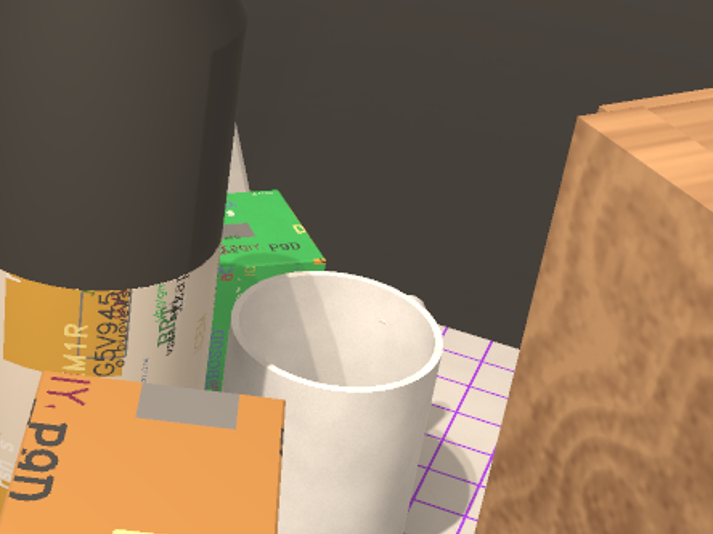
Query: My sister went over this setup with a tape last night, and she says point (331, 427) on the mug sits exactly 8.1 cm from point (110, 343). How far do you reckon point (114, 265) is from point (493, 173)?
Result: 171.8 cm
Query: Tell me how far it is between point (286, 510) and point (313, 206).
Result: 147.8 cm
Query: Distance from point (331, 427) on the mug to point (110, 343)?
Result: 8.1 cm
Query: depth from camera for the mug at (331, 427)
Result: 43.3 cm
